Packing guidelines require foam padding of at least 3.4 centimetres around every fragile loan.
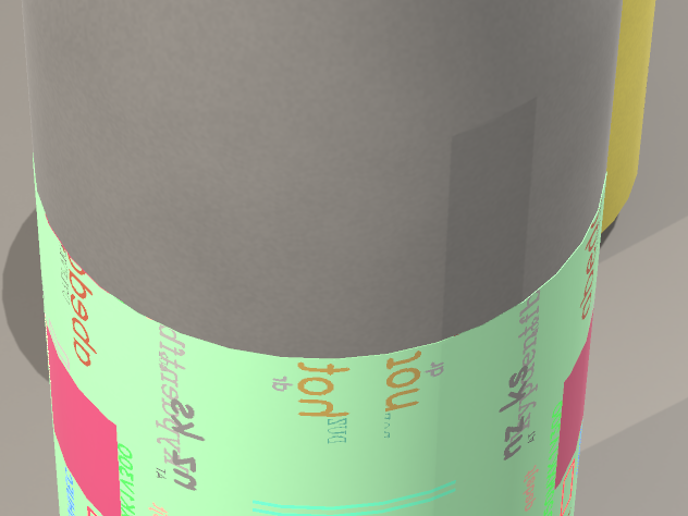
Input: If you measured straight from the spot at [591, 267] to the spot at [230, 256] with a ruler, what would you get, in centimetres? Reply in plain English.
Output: It comes to 5.9 centimetres.
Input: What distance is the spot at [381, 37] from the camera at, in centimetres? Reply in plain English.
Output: It's about 38.5 centimetres away.
